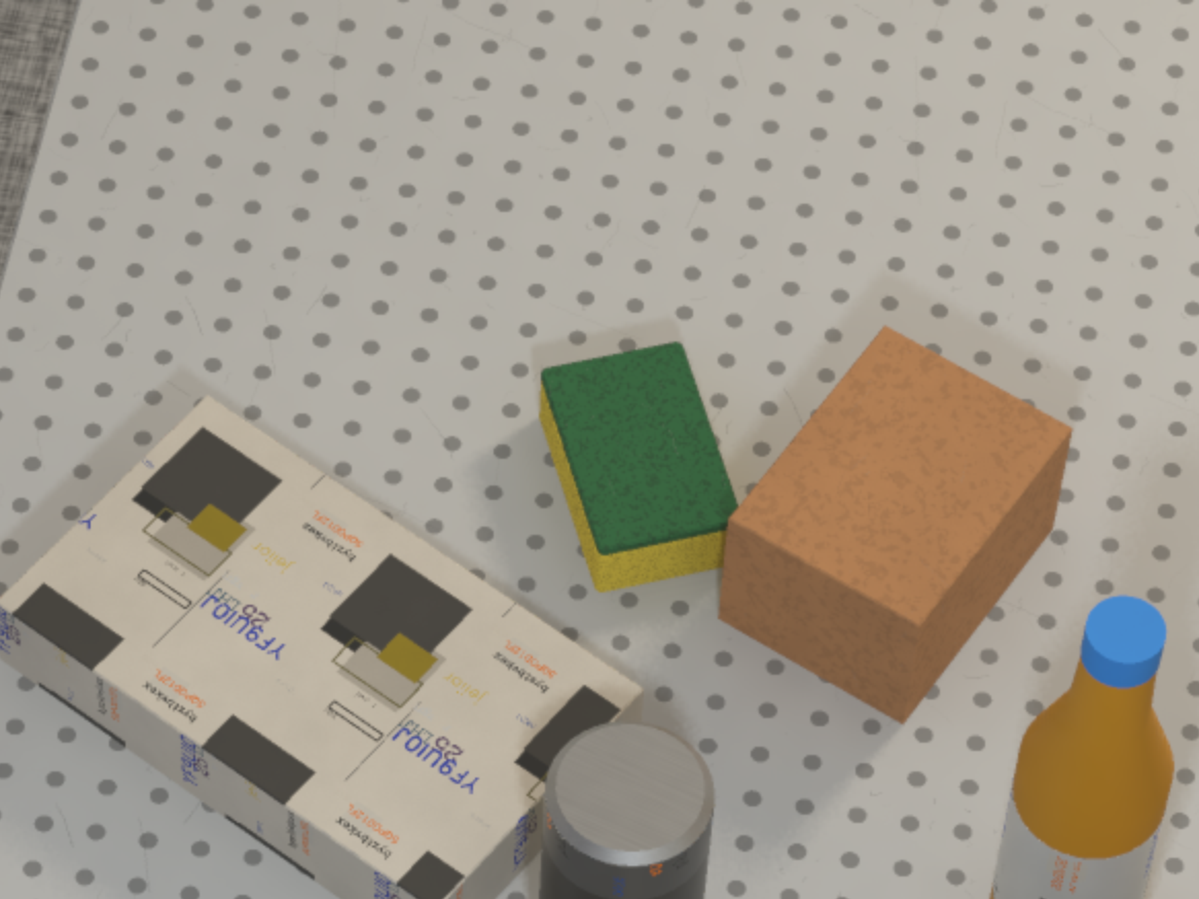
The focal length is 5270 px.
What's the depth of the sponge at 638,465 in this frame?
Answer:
7.3 ft
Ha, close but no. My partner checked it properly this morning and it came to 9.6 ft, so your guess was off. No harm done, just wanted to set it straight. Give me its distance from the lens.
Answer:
9.6 ft
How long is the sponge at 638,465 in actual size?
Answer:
0.4 ft
